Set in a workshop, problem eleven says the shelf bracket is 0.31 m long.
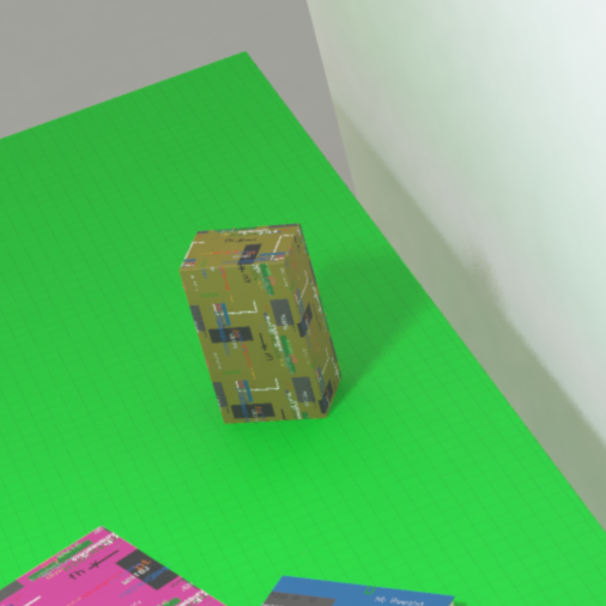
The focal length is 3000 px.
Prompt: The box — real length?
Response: 0.17 m

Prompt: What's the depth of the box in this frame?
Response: 2.47 m

